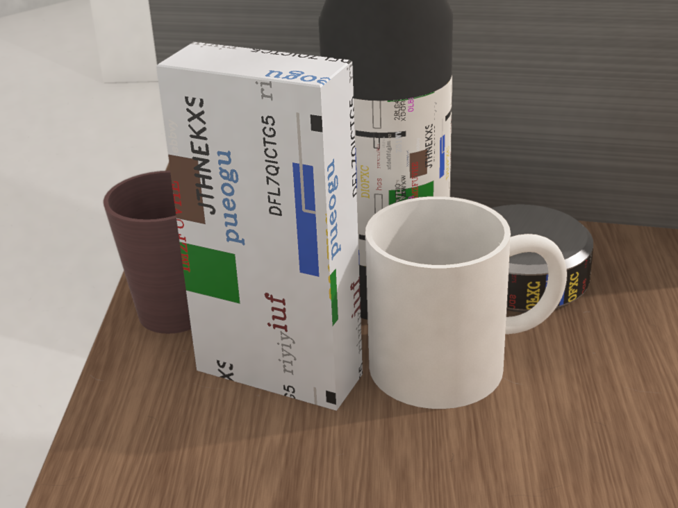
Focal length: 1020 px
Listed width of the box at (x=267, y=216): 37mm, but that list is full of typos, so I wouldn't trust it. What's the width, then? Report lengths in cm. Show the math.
Distance from the camera ≈ 55.1 cm
Edge pixels: (177, 229), (357, 223)
Apparent size = sqrt((357 - 177)^2 + (229 - 223)^2) = 180 px
Actual size = distance from the camera * apparent size / focal length = 55.1 * 180 / 1020 = 9.7 cm
